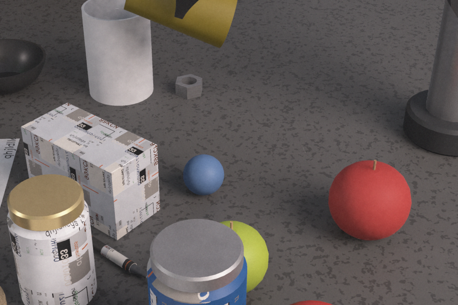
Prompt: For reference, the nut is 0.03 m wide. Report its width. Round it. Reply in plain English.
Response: According to the information above, 0.03 m.

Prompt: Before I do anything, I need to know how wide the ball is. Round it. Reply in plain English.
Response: 0.04 m

